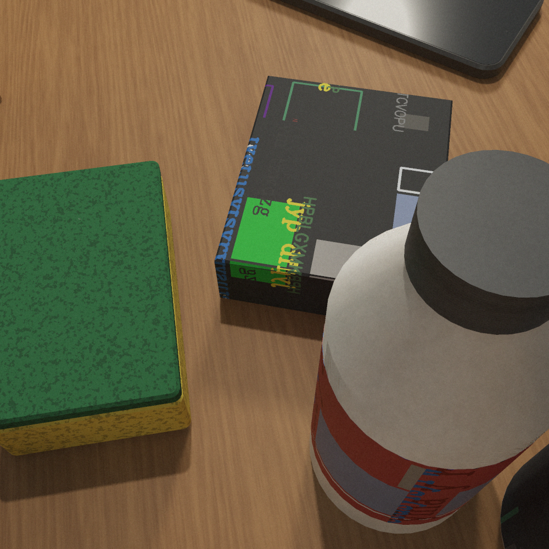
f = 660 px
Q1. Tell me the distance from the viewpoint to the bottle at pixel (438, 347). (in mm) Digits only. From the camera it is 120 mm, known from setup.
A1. 120

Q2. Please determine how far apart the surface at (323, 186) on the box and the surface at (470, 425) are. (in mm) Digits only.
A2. 134

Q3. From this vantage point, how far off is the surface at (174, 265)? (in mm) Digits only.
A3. 250

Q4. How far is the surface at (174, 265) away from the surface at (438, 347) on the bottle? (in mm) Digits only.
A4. 148

